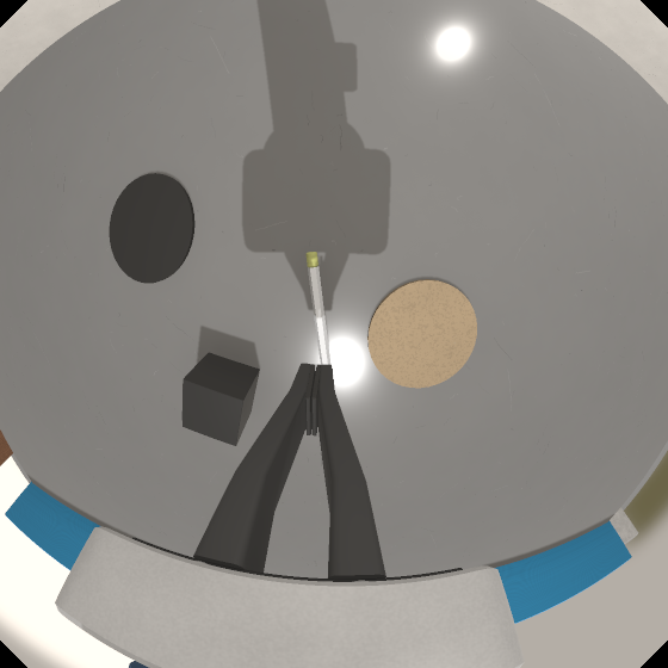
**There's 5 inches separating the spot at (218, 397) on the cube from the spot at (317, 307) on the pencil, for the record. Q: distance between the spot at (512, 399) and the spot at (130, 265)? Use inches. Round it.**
20 inches

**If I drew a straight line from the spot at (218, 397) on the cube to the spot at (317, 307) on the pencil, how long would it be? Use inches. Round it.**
The answer is 5 inches.

